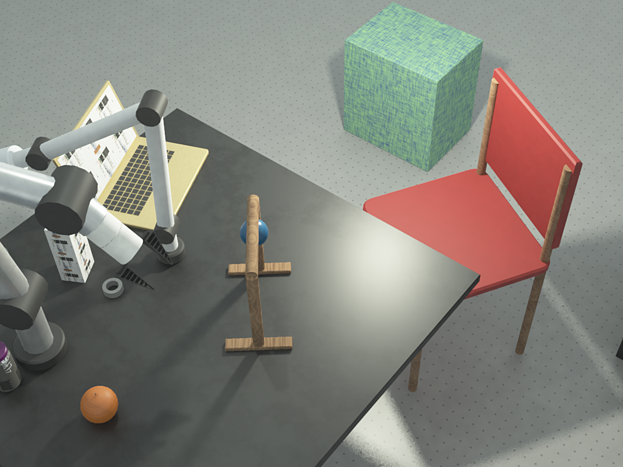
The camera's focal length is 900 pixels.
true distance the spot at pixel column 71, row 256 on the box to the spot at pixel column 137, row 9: 2.29 metres
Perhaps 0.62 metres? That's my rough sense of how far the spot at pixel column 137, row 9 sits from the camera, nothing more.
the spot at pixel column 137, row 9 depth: 4.21 metres
